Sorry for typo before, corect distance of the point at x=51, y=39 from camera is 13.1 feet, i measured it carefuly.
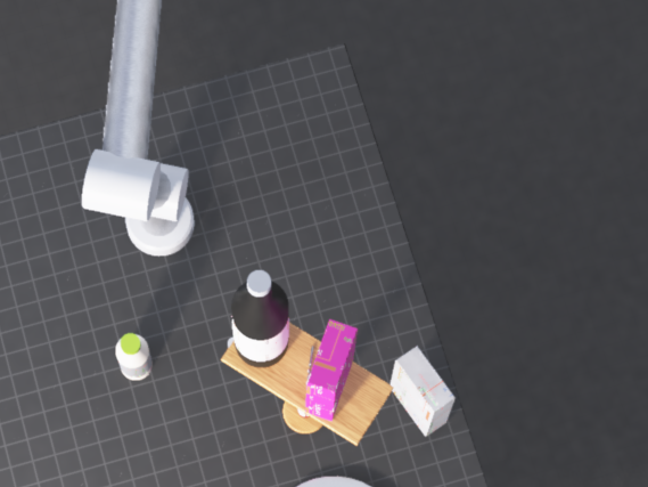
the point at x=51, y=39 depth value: 13.1 feet.
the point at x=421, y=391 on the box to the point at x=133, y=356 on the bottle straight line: 1.4 feet.
